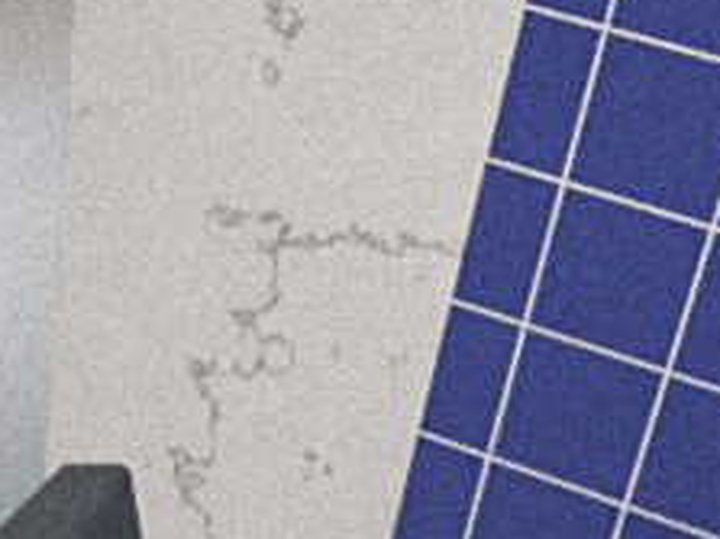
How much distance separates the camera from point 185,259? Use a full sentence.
Point 185,259 is at a depth of 0.303m.

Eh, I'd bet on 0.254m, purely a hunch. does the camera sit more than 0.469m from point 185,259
No

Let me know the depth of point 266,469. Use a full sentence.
Point 266,469 has a depth from the camera of 0.306m.

